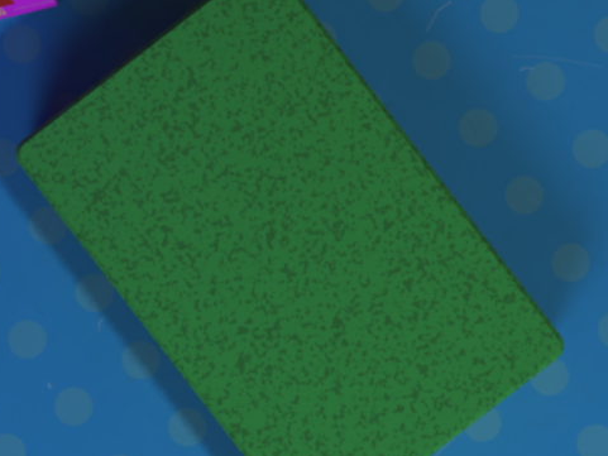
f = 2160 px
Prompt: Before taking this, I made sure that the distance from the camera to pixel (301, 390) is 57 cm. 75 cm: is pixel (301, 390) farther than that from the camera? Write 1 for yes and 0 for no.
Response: 0

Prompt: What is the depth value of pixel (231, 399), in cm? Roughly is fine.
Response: Around 57 cm

